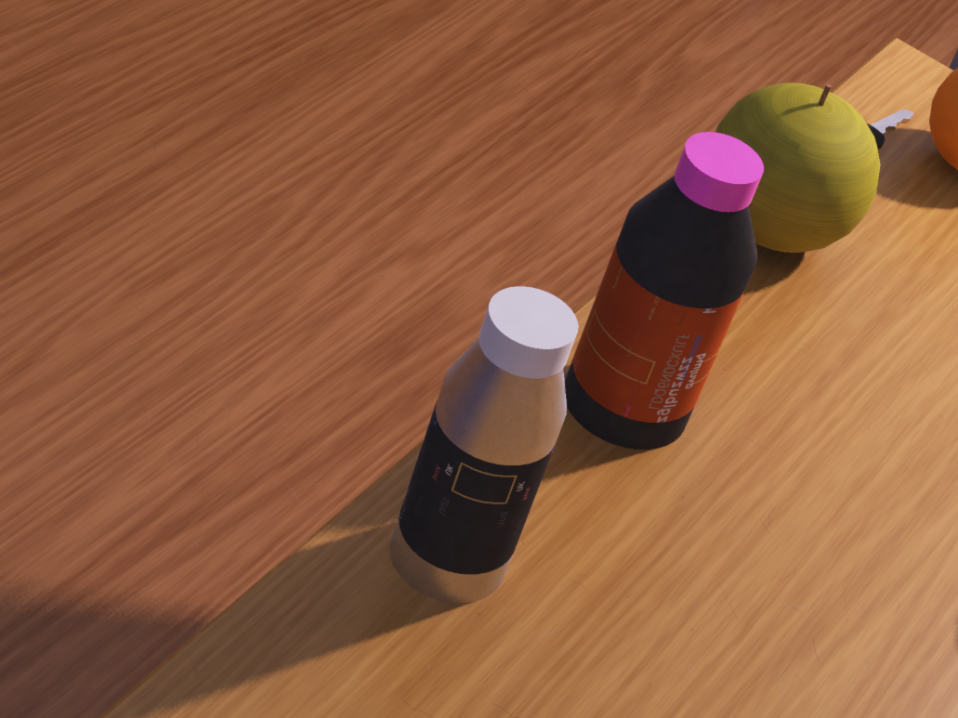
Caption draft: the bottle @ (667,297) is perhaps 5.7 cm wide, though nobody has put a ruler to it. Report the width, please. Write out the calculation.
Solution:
Distance ≈ 82.4 cm
Opposite edges: (608, 264), (733, 314)
Span in the image = √((733 − 608)² + (314 − 264)²) = 135 px
Focal length ≈ 2220 px
True span = distance × span in the image ÷ focal length = 82.4 × 135 ÷ 2220 = 5.0 cm
